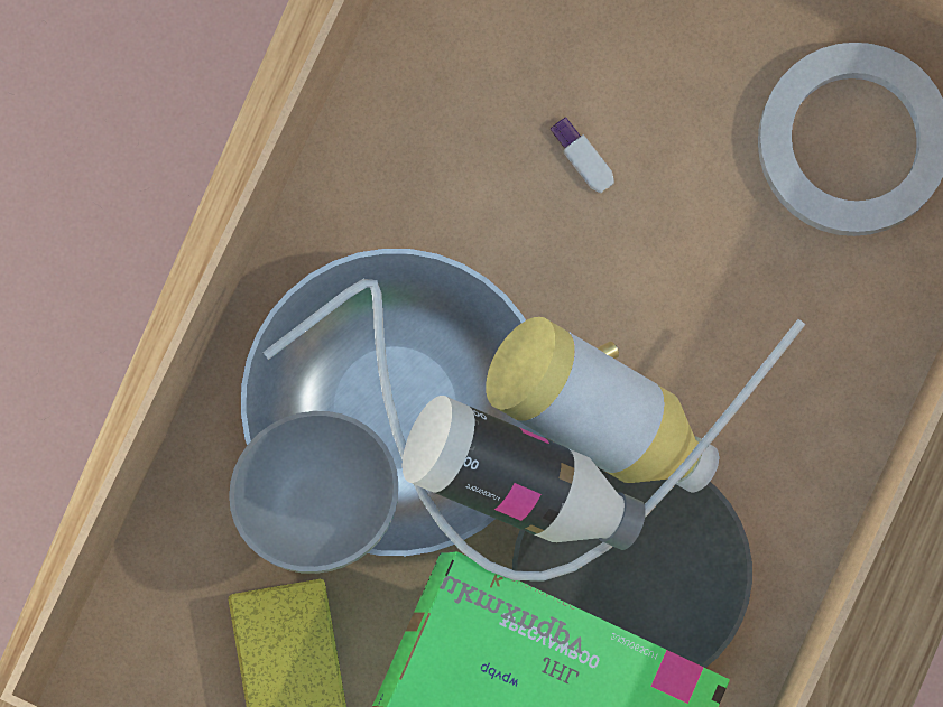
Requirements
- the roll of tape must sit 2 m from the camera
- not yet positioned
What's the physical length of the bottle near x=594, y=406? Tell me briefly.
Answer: 0.12 m end to end.
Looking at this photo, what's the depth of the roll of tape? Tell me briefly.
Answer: Depth: 3.22 m.
